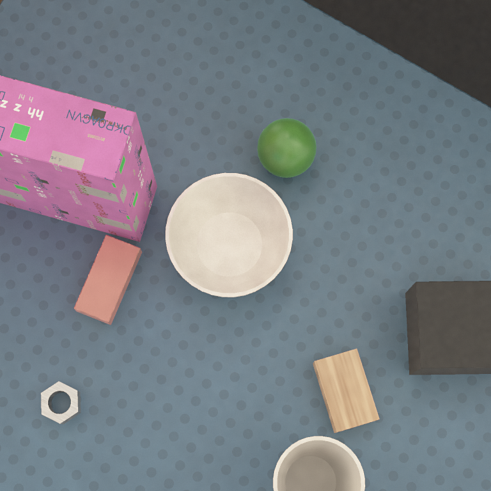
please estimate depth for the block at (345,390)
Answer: 0.899 m
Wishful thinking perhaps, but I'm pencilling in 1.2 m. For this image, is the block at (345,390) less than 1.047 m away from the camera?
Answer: Yes
